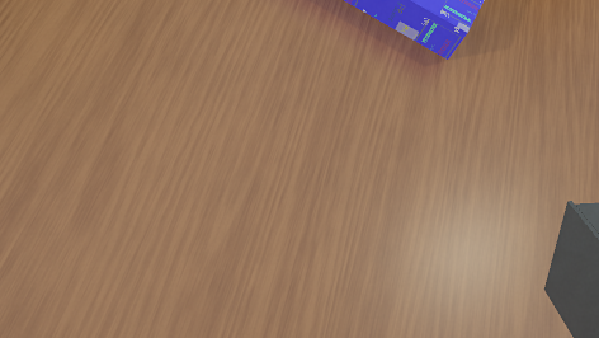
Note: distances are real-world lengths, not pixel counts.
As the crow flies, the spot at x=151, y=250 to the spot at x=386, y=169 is 13.3 cm.
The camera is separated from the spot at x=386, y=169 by 33.4 cm.
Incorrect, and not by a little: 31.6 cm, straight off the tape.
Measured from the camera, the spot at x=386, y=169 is 31.6 cm away.
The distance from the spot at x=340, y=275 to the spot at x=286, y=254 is 2.7 cm.
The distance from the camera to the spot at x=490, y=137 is 34.3 cm.
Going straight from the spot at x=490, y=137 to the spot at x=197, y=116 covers 16.3 cm.
